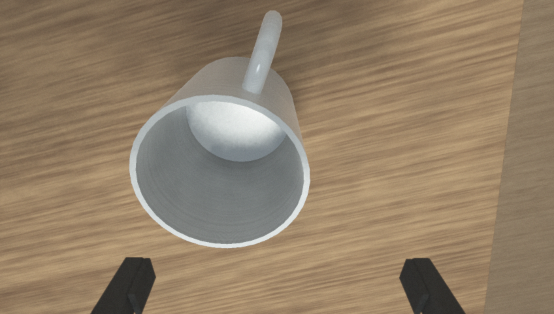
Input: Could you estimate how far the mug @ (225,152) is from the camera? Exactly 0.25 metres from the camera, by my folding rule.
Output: 0.25 metres
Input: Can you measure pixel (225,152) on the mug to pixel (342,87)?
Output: 0.11 metres
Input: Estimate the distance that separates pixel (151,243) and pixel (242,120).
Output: 0.17 metres
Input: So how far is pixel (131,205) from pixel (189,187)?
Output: 0.118 metres
